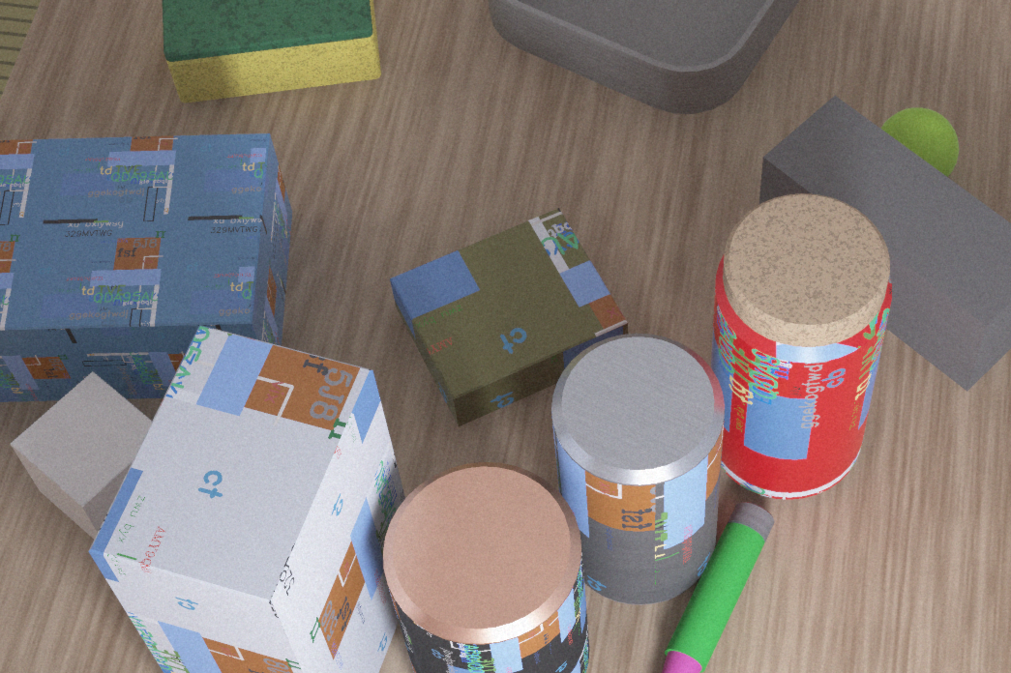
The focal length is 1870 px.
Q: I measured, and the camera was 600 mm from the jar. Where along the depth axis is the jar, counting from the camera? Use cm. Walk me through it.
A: Depth = 60.0 cm (your figure)
There's nothing to calculate: the depth is 60.0 cm.
